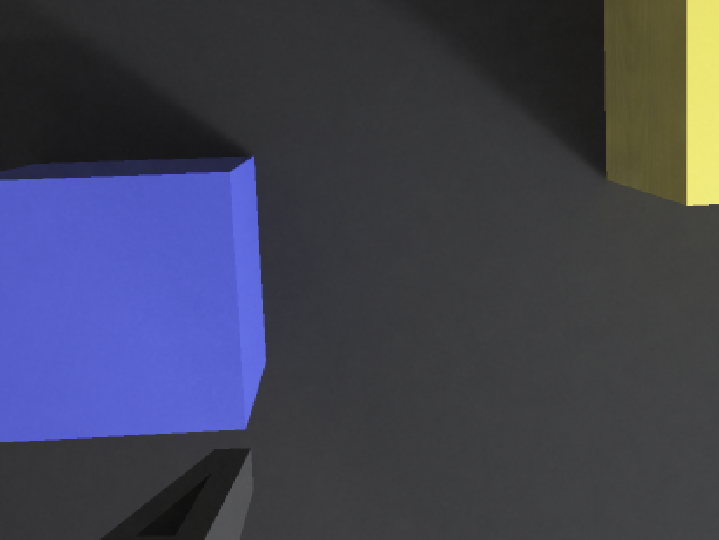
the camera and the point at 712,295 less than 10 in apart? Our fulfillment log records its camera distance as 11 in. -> No
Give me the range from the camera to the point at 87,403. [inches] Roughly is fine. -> About 9 in
